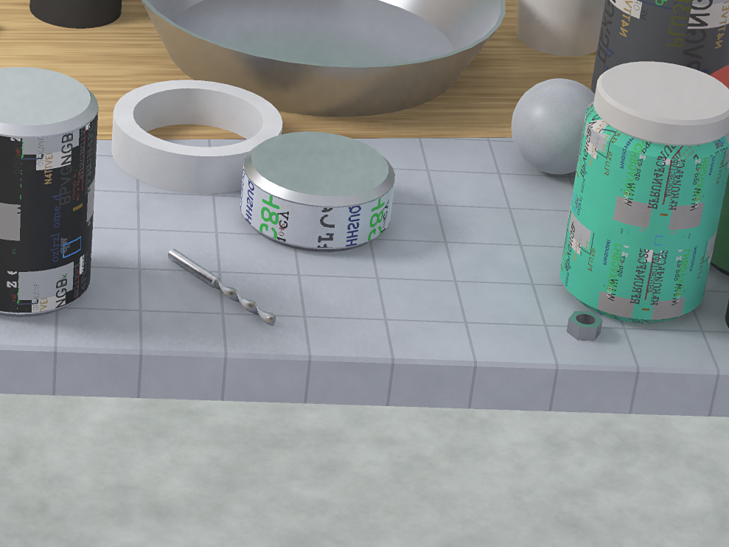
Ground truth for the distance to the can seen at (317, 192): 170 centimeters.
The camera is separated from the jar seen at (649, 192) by 161.4 centimeters.
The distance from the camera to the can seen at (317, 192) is 170 centimeters.
